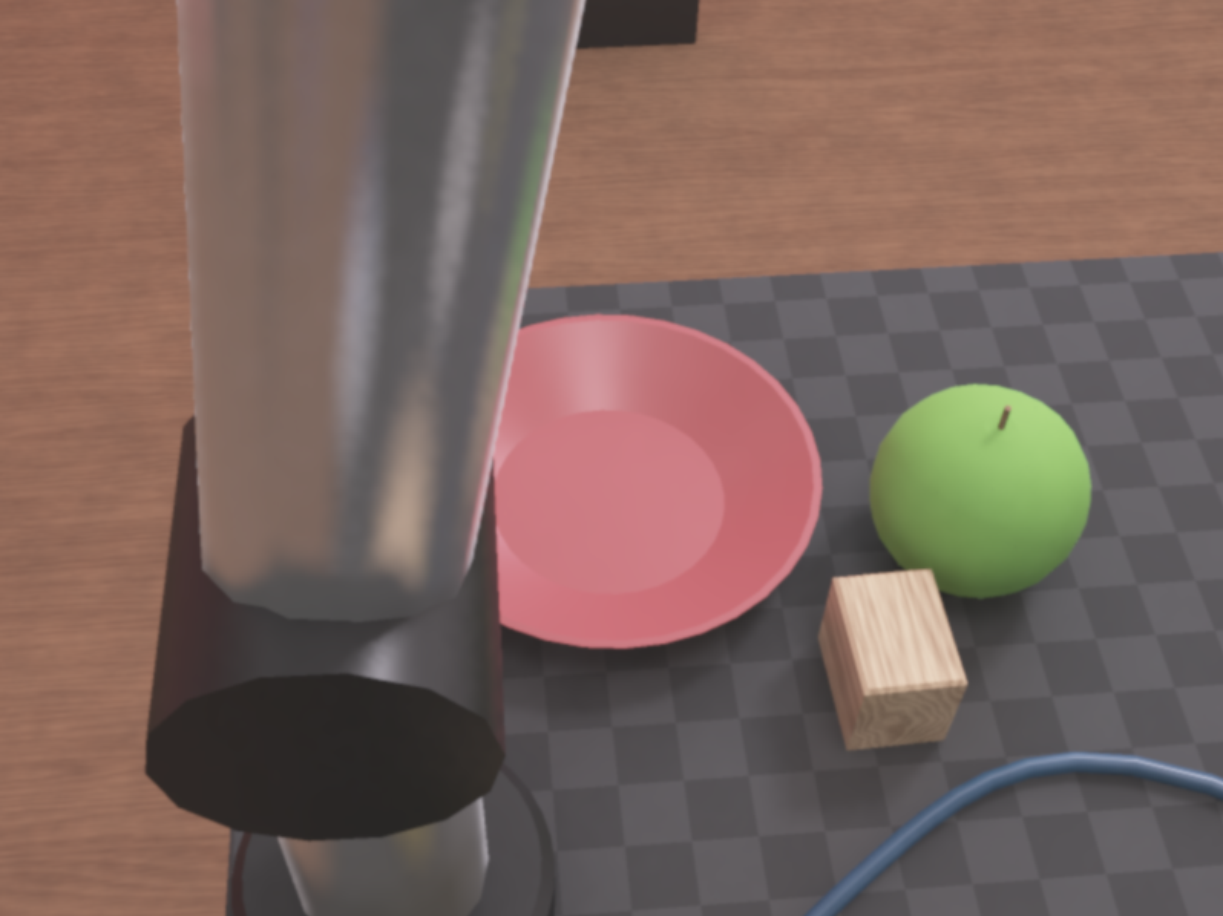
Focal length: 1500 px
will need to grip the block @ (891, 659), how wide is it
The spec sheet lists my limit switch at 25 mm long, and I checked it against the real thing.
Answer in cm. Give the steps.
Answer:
Depth ≈ 50.4 cm
Opposite edges: (827, 674), (954, 642)
Size in the image = √((954 − 827)² + (674 − 642)²) = 131 px
True size = depth × size in the image / focal length = 50.4 × 131 / 1500 = 4.4 cm
